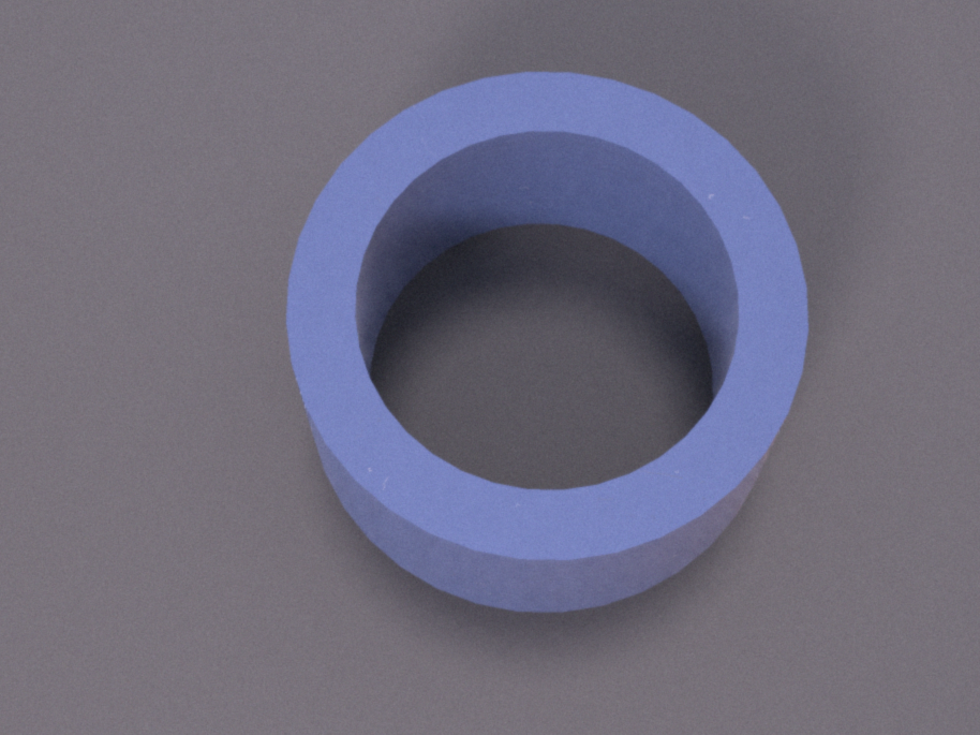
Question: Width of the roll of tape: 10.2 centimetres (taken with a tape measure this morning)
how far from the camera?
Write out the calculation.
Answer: Physical size: about 10.2 cm (as stated)
Edges: (307, 412), (800, 264)
Size in pixels = sqrt((800 - 307)^2 + (412 - 264)^2) = 515 px
Focal length: about 1920 px
Depth = focal length * physical size / size in pixels = 1920 * 10.2 / 515 = 38.0 cm
